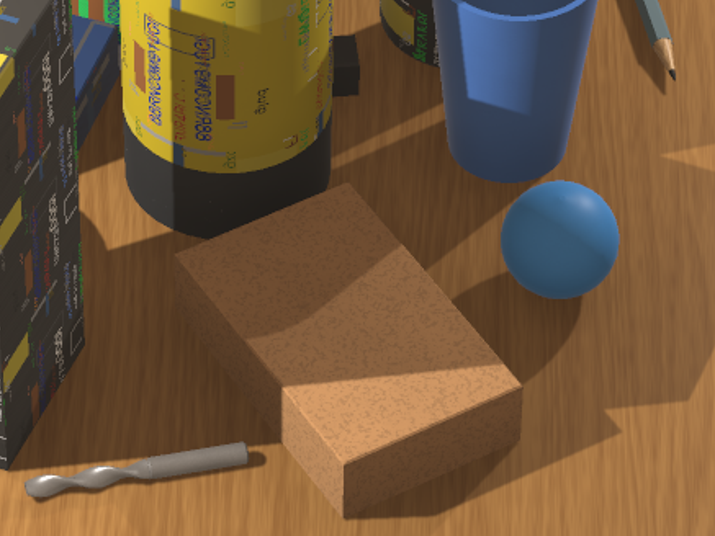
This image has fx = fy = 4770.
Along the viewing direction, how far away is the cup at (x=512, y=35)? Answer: Approximately 6.4 ft.
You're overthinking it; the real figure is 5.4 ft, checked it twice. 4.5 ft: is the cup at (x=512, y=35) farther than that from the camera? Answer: Yes.
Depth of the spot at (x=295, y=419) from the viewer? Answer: Depth: 5.3 ft.
